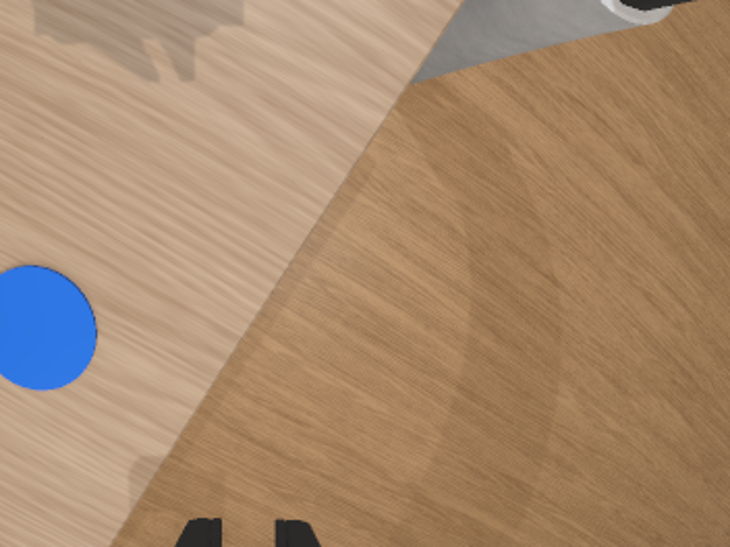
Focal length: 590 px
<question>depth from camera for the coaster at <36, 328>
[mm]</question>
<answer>That's 365 mm.</answer>
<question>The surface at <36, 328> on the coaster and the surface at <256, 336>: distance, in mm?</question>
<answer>~799 mm</answer>
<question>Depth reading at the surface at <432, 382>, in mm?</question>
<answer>Close to 1249 mm.</answer>
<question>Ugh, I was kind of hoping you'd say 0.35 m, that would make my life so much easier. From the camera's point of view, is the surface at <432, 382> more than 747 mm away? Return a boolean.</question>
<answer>True</answer>
